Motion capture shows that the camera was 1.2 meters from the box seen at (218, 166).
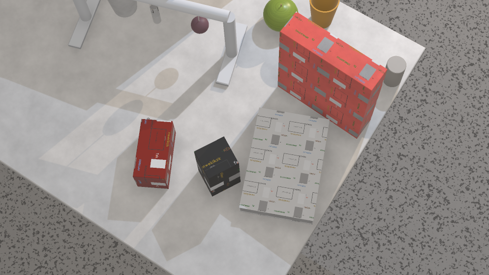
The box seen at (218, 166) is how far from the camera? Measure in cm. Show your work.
Depth = 120.0 cm (as stated)
There's nothing to calculate: the depth is 120.0 cm.
